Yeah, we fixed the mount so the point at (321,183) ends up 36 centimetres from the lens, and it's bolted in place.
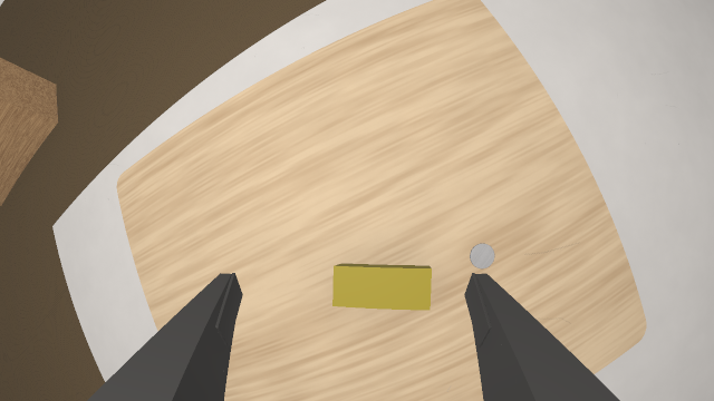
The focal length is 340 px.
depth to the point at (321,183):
36 centimetres
